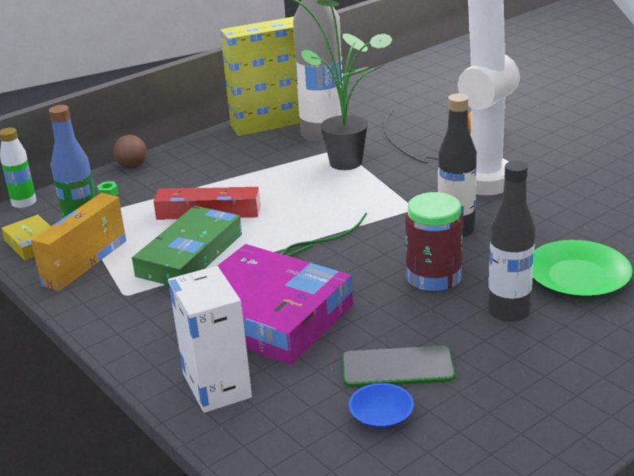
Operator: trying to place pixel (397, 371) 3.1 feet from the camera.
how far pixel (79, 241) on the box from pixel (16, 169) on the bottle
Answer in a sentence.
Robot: A straight line from pixel (79, 241) on the box to pixel (16, 169) on the bottle would be 0.9 feet long.
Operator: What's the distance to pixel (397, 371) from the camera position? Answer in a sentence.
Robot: The distance from the camera to pixel (397, 371) is 4.3 feet.
